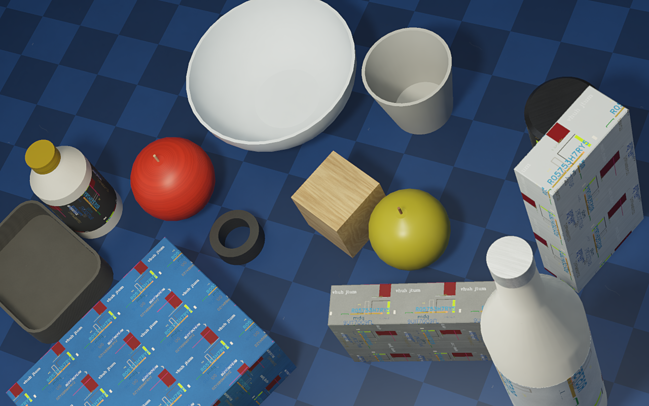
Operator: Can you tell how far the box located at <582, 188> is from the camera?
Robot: Estimated at 101.8 cm.
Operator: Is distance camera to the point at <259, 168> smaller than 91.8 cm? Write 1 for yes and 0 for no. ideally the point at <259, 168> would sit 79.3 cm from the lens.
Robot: 0
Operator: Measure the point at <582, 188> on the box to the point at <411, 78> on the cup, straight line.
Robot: The distance is about 30.6 cm.
